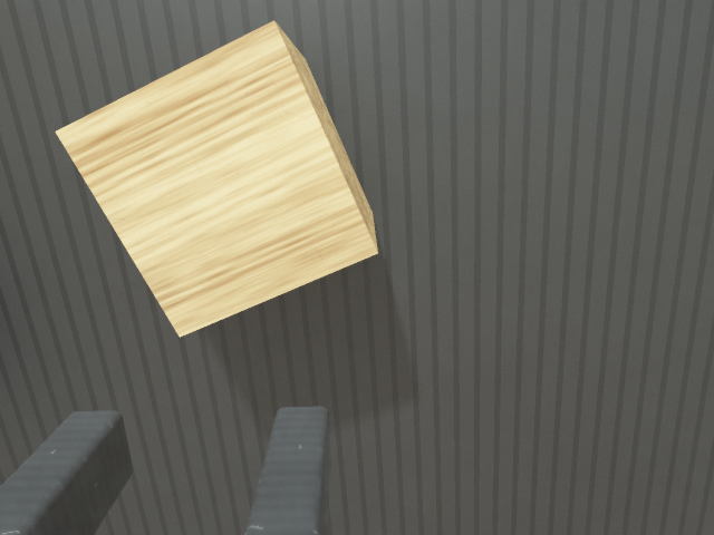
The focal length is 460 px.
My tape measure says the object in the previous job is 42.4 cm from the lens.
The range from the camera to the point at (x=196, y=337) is 19.9 cm.
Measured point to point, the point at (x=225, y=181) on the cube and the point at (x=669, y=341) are 19.4 cm apart.
